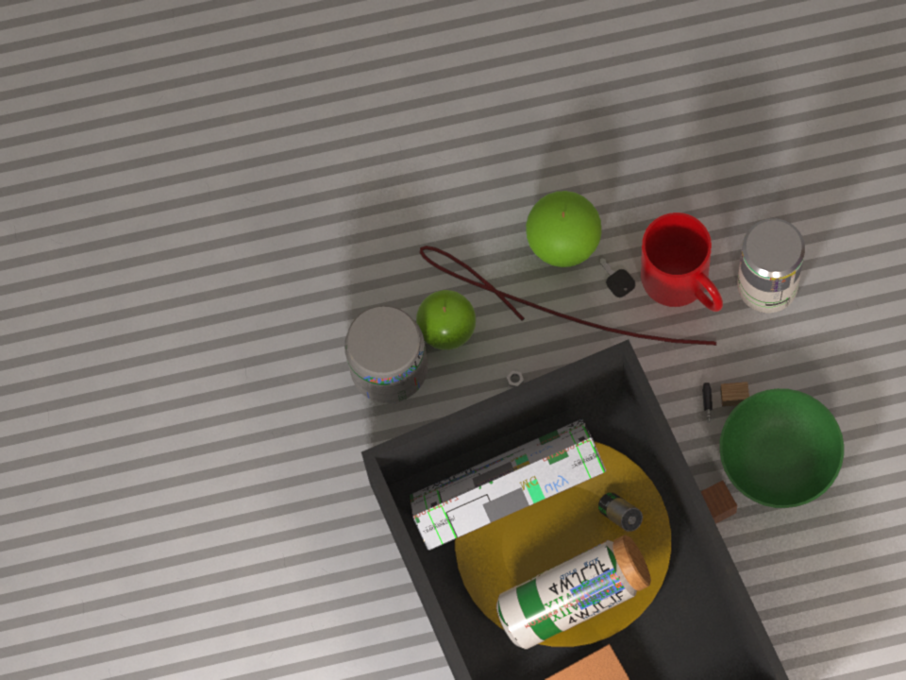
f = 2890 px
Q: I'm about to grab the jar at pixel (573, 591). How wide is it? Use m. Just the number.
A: 0.06
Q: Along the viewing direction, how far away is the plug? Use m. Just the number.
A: 3.09
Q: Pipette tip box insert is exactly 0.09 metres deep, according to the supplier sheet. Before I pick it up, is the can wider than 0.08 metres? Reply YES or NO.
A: NO
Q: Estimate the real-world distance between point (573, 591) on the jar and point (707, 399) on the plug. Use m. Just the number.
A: 0.29
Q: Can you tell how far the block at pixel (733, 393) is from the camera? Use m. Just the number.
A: 3.08
